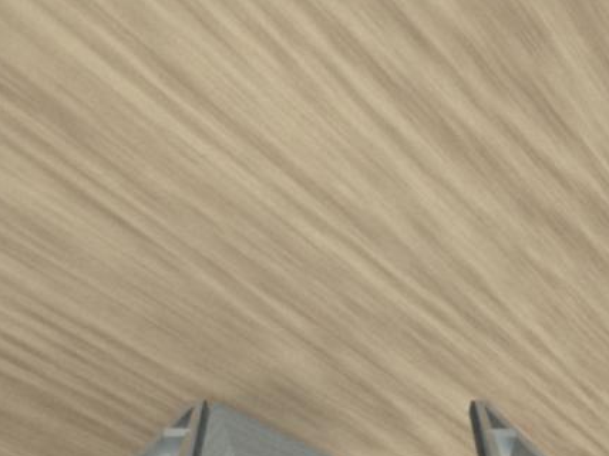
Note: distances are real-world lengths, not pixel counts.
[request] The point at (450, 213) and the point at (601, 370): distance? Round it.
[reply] 4 inches.
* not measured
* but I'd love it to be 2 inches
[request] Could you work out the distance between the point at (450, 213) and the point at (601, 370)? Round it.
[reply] 4 inches.
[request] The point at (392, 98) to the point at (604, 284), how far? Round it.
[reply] 5 inches.
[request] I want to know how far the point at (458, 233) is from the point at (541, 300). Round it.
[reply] 2 inches.
